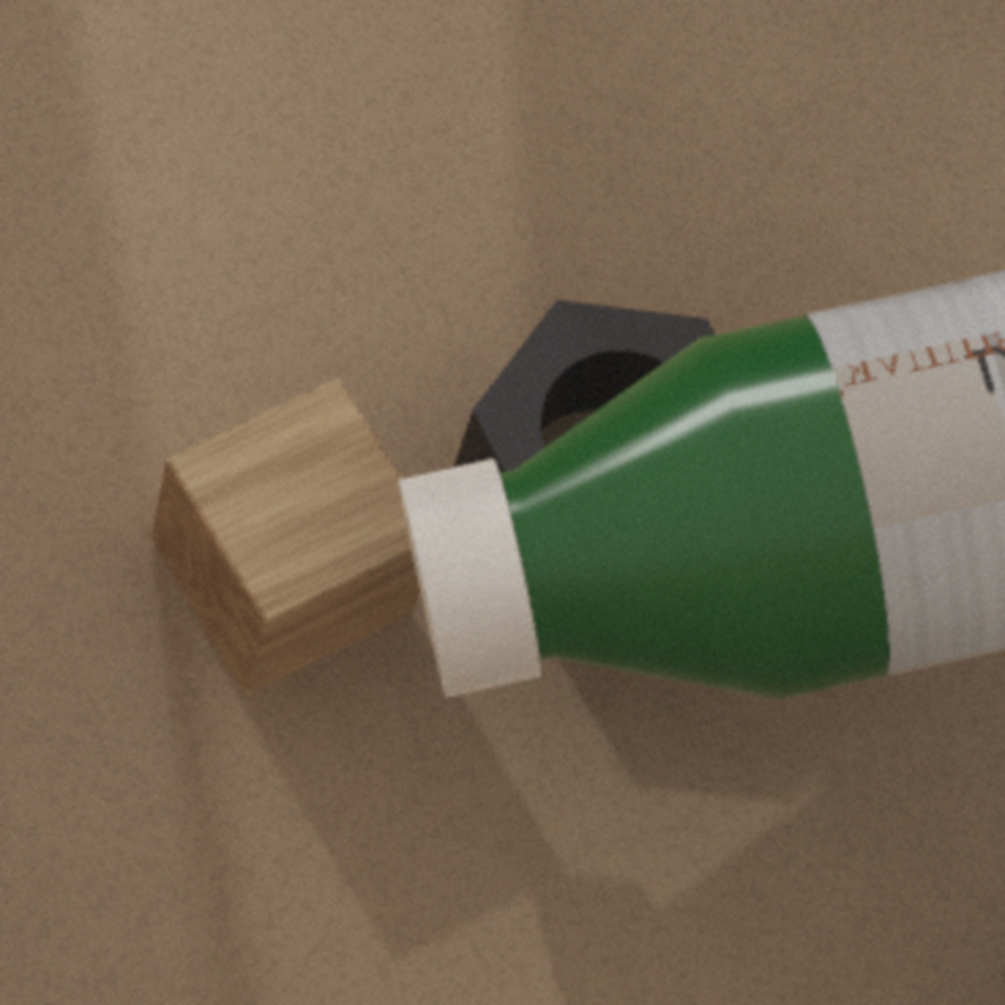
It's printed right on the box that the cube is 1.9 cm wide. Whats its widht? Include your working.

True size = 1.9 cm (as stated)
There's nothing to calculate: the width is 1.9 cm.
